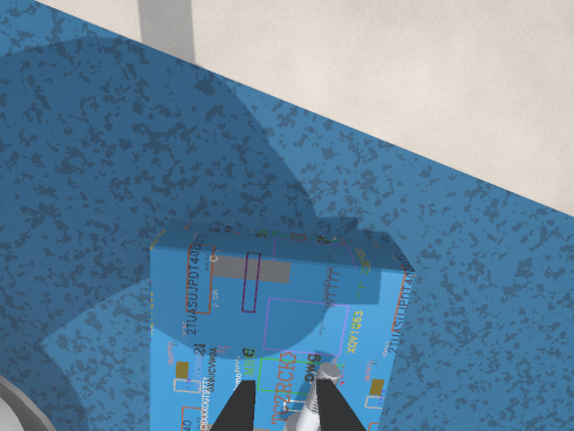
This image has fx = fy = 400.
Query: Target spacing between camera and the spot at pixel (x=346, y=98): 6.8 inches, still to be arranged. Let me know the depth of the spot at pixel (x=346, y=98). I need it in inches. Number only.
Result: 5.6
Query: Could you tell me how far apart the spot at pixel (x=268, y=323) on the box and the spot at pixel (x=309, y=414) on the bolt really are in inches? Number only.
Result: 1.4
